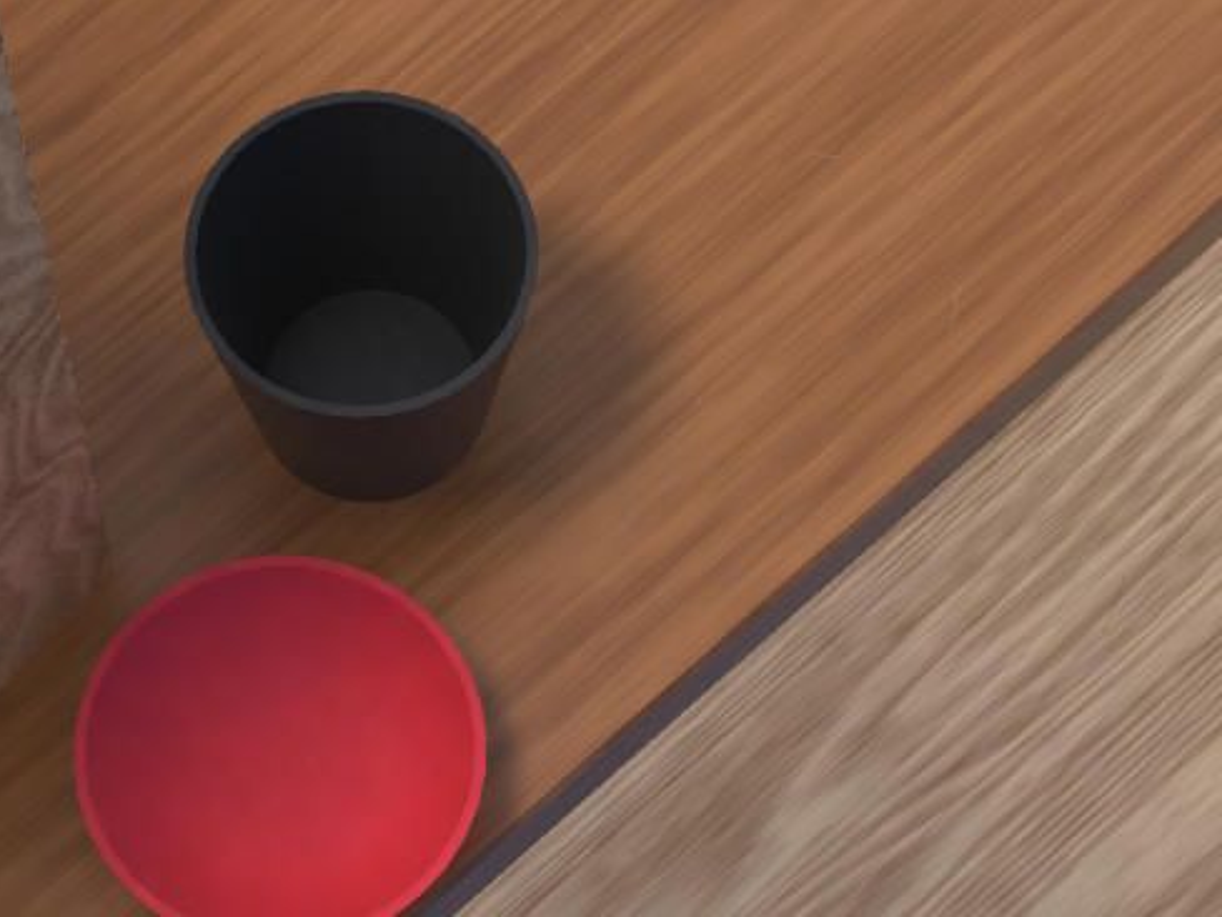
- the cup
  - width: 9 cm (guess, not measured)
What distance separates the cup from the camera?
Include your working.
Real size: about 9.0 cm
Edges: (226, 371), (526, 201)
Size in pixels = sqrt((526 - 226)^2 + (371 - 201)^2) = 345 px
Focal length: about 5470 px
Depth = focal length * real size / size in pixels = 5470 * 9.0 / 345 = 142.7 cm
